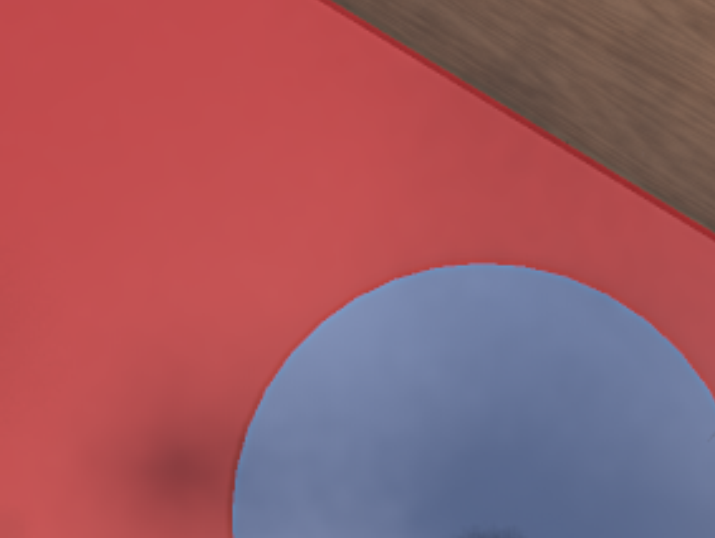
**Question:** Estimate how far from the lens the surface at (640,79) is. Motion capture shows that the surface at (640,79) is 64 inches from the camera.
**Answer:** 64 inches

